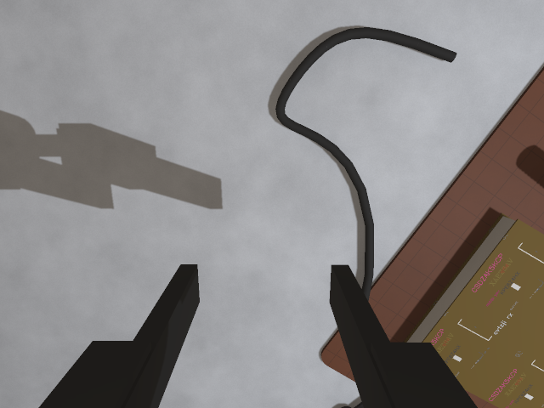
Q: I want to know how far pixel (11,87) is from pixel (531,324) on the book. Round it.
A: Straight line: 0.44 m.
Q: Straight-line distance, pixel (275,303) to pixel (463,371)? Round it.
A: Around 0.16 m.
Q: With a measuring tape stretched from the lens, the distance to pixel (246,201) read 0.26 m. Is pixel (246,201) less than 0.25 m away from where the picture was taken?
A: no
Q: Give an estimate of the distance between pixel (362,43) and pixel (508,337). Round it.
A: Straight line: 0.25 m.
